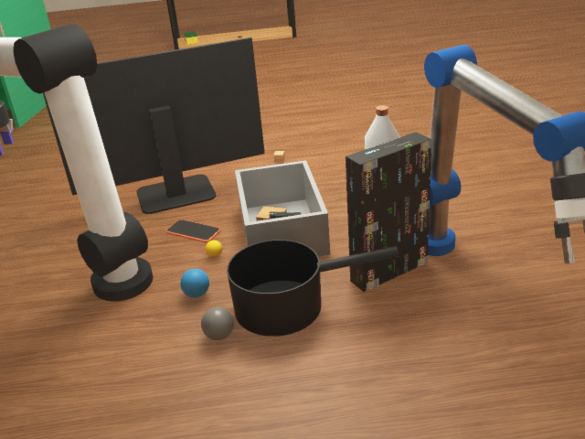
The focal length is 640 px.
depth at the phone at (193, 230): 174 centimetres
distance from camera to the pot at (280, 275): 151 centimetres
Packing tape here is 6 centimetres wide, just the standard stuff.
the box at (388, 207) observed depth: 139 centimetres
